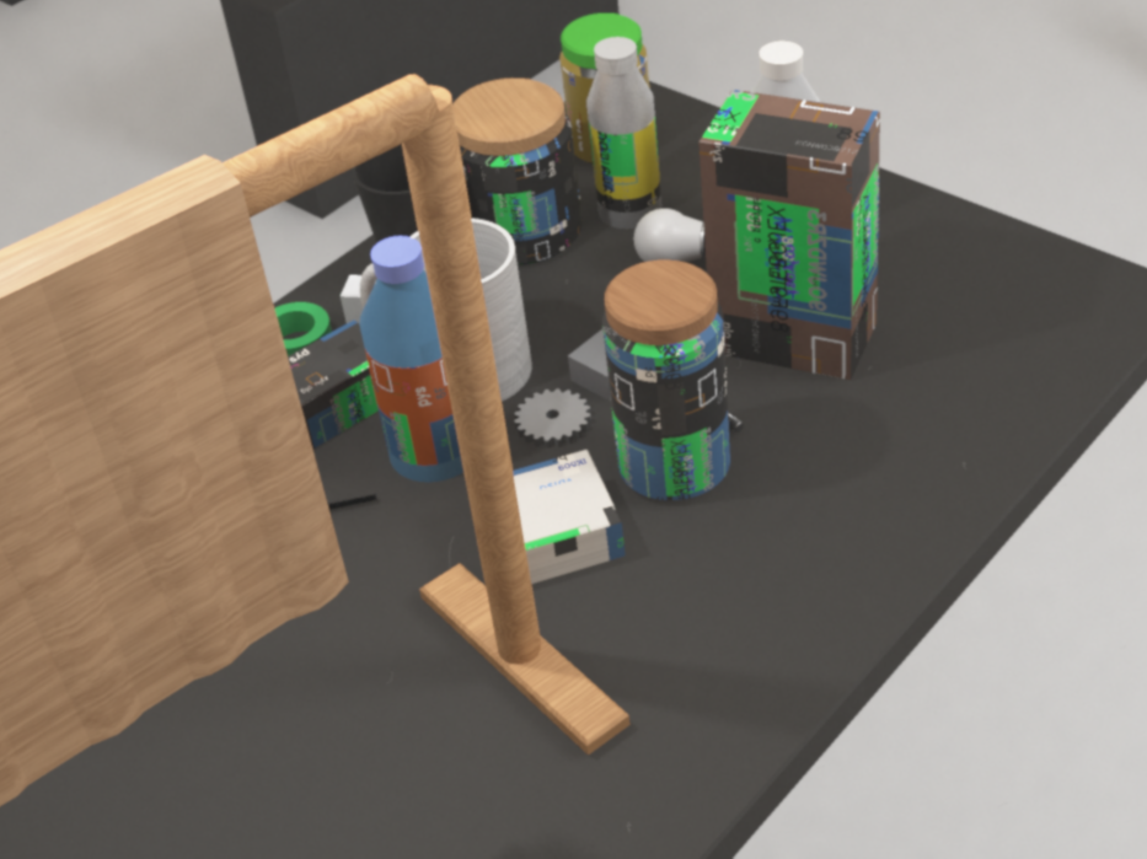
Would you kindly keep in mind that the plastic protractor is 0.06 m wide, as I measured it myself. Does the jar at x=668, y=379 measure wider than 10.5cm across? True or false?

false

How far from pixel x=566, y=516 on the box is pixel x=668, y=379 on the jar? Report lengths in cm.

10.7cm

